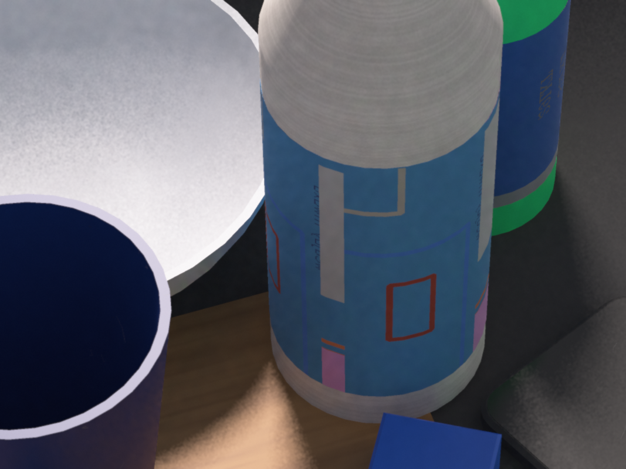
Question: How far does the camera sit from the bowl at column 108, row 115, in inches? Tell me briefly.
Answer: Looks like 38 in.

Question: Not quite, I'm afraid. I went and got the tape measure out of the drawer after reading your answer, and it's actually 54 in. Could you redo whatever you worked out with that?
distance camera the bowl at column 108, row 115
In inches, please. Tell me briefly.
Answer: 54 in.

